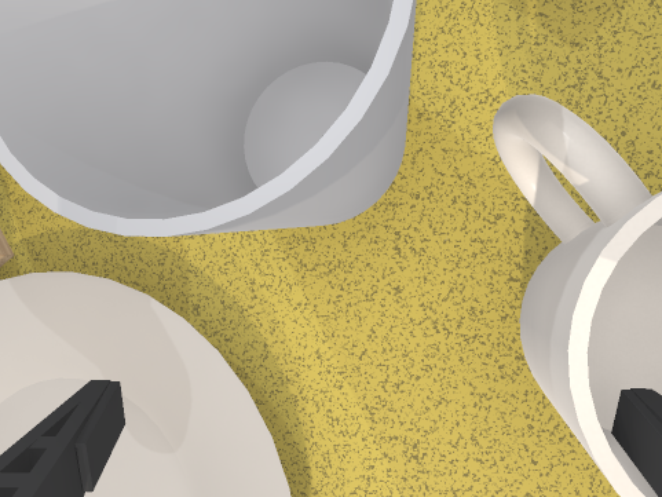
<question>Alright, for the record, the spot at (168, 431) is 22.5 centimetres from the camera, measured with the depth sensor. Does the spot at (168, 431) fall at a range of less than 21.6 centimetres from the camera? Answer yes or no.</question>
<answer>no</answer>
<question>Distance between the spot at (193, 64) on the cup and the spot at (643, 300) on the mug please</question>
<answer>about 16.7 centimetres</answer>
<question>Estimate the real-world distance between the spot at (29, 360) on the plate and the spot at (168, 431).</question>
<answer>about 7.2 centimetres</answer>
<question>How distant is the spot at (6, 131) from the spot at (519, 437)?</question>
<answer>about 18.2 centimetres</answer>
